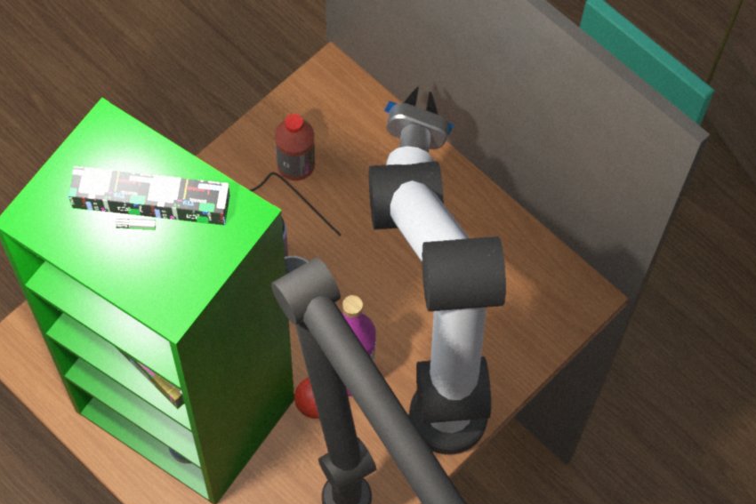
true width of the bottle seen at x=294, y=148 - 7 cm
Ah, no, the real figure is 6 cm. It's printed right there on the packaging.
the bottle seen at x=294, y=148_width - 6 cm
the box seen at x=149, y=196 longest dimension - 18 cm
